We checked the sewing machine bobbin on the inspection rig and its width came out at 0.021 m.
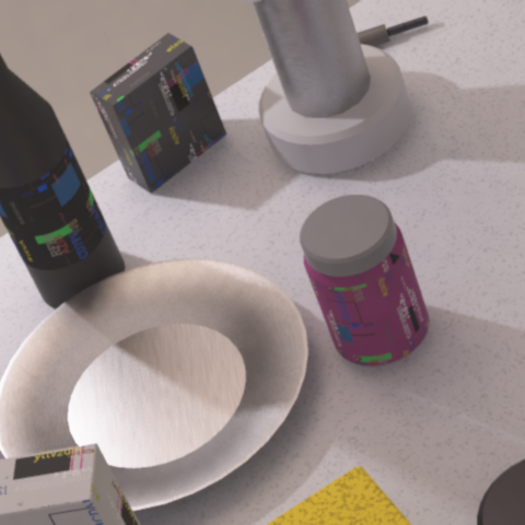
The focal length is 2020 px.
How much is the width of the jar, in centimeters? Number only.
5.9
